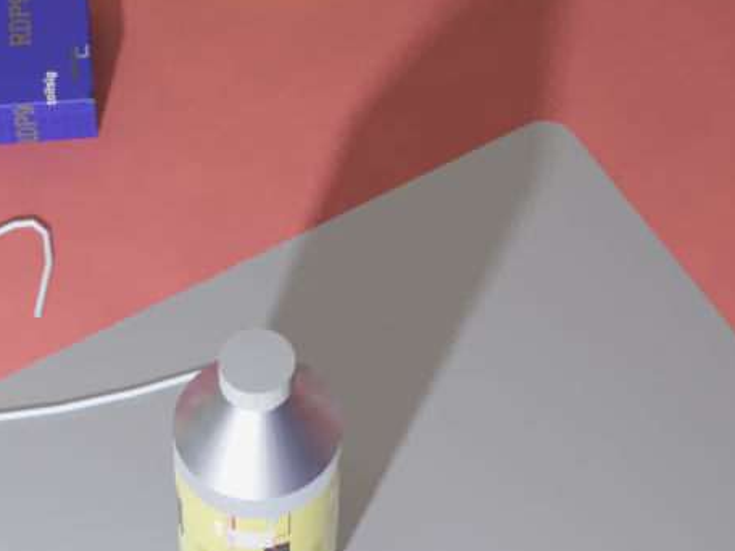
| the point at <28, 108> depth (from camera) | 116 cm |
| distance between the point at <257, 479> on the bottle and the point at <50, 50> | 32 cm |
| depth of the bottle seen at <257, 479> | 94 cm |
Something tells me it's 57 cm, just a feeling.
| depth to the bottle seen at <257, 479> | 94 cm |
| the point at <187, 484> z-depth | 97 cm |
